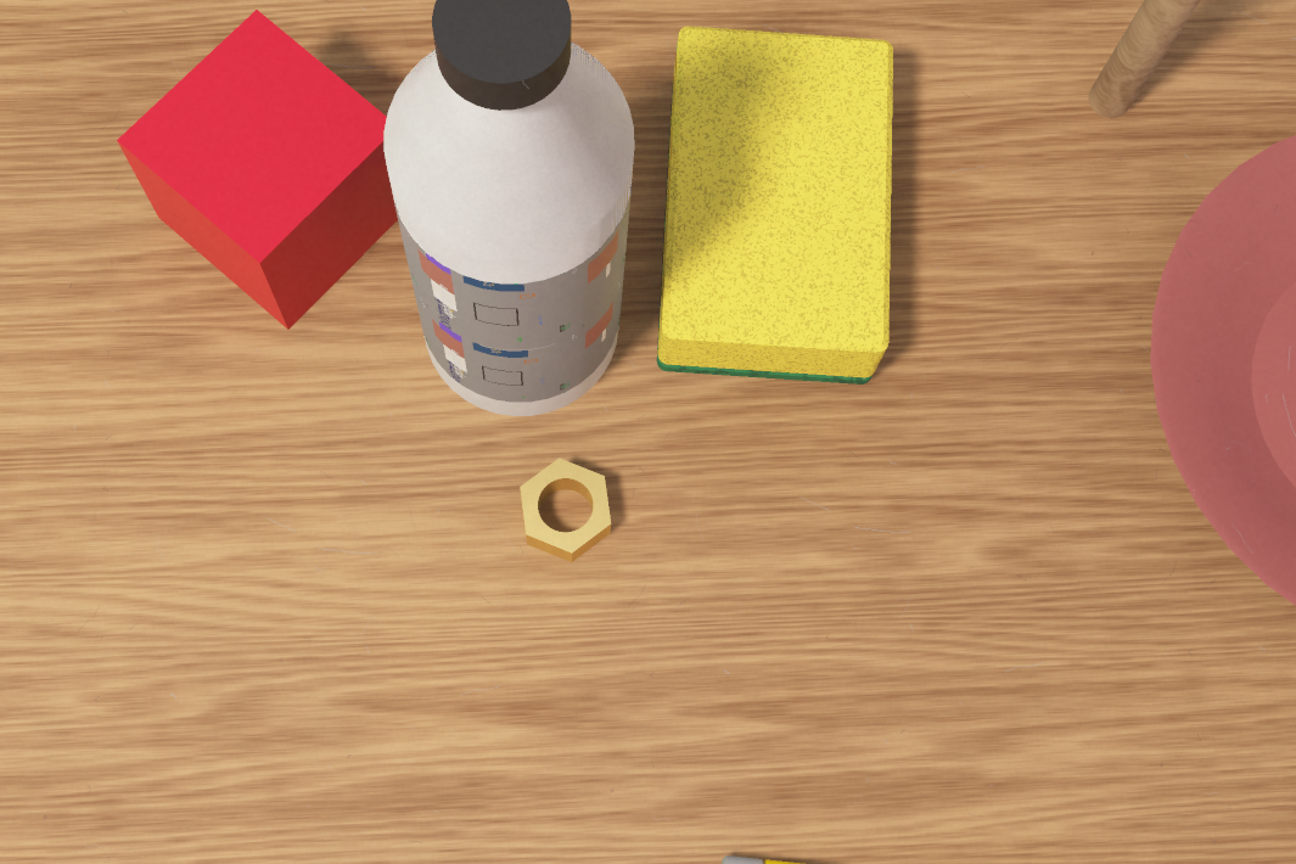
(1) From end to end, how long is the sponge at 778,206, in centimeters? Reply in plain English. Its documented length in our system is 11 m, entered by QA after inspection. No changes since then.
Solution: It looks closer to 10.9 centimetres, so I'd double-check that 11 m.
